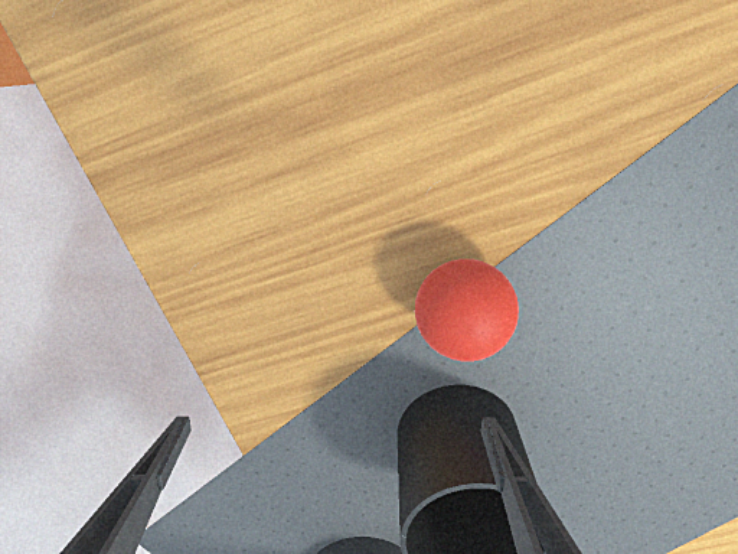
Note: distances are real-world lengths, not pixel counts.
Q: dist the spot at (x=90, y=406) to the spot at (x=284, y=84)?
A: 23.8 inches.
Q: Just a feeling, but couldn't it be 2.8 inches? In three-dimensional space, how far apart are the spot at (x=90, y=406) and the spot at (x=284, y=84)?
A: 23.8 inches.
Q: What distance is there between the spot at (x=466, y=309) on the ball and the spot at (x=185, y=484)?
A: 29.6 inches.
